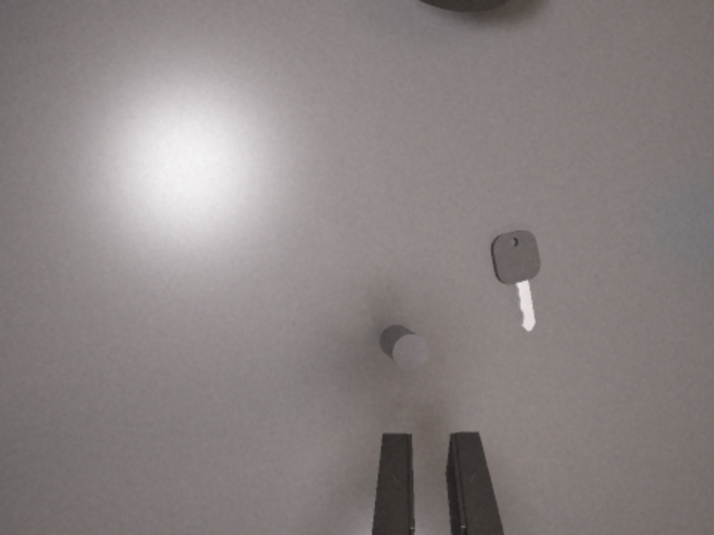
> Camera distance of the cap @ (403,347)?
17.8 cm
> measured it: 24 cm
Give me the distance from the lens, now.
24 cm
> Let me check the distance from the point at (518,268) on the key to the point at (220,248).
17.9 cm
